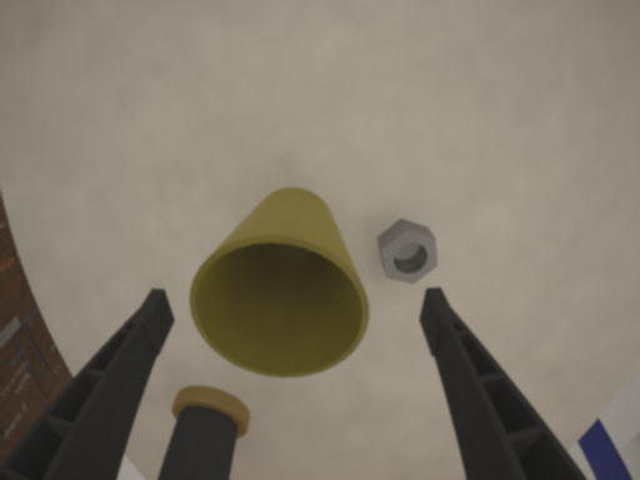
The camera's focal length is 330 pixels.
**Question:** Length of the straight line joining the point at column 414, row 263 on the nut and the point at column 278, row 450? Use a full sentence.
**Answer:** Measured point to point, the point at column 414, row 263 on the nut and the point at column 278, row 450 are 0.321 m apart.

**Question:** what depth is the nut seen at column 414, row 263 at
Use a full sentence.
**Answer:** Seen from the camera, the nut seen at column 414, row 263 lies at a depth of 0.238 m.

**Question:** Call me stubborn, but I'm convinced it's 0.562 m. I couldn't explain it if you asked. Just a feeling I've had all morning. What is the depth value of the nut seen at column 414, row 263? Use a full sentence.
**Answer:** The nut seen at column 414, row 263 sits 0.238 m from the camera.

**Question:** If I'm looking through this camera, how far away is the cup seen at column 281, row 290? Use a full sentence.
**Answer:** The cup seen at column 281, row 290 is at a depth of 0.213 m.

